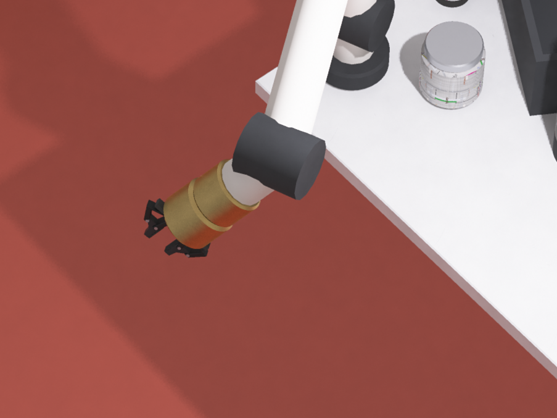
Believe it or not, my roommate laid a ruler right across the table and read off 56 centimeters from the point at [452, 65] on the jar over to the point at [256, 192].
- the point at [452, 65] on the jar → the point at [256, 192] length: 56 centimeters
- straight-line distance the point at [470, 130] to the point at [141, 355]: 100 centimeters
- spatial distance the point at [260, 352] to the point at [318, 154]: 136 centimeters
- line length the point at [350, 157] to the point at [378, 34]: 17 centimeters
